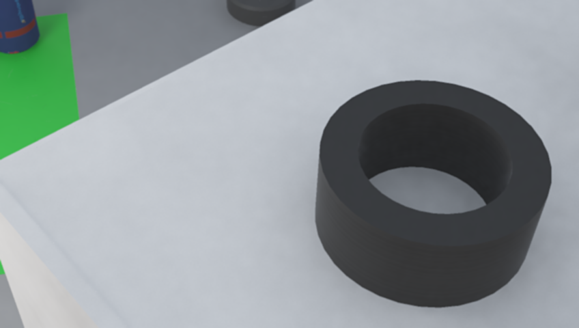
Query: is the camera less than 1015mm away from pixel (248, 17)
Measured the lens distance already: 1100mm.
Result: nope
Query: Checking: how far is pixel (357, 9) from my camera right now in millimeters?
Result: around 501mm
